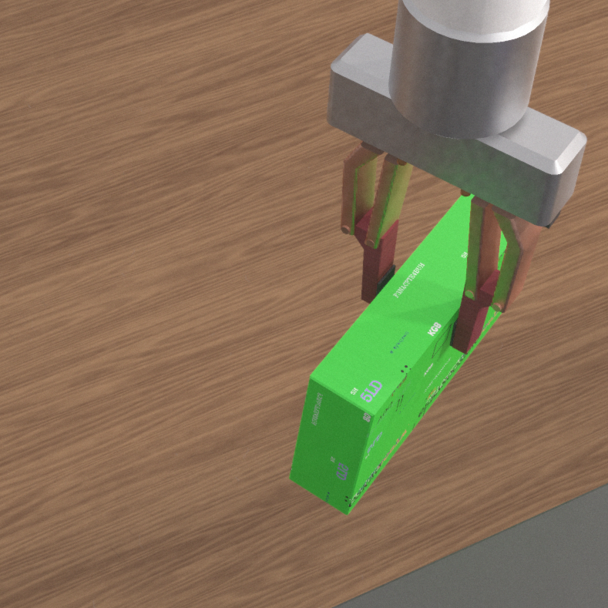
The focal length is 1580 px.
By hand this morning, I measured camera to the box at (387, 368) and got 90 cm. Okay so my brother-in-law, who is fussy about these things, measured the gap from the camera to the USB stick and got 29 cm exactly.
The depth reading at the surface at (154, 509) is 232 cm.
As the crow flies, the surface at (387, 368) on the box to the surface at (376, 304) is 4.6 cm.
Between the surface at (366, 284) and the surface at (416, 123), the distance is 17.8 cm.
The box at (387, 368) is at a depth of 90 cm.
